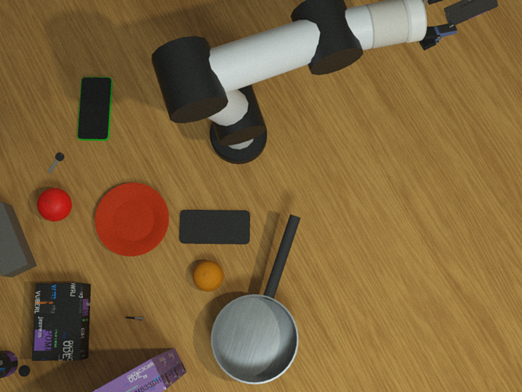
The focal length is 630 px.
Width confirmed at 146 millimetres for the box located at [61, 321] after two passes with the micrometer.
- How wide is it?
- 146 millimetres
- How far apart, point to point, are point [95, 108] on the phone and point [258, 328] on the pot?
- Roughly 807 millimetres
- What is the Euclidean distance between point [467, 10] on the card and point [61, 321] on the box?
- Roughly 1300 millimetres
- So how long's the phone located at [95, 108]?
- Roughly 195 millimetres
